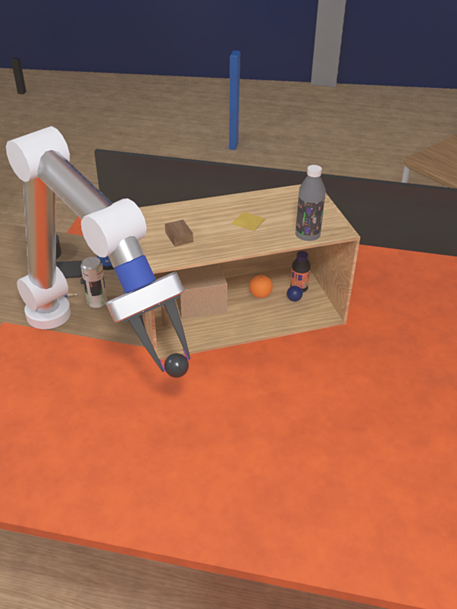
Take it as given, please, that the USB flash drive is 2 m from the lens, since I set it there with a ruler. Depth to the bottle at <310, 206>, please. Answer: 1.47 m.
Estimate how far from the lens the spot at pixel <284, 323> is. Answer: 1.7 m.
